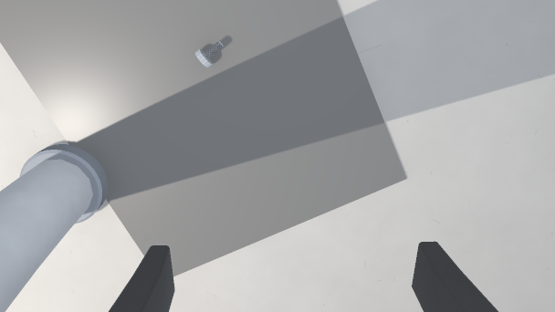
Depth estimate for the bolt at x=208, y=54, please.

0.418 metres

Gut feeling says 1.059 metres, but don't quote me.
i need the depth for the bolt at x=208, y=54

0.418 metres

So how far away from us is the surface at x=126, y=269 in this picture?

0.517 metres

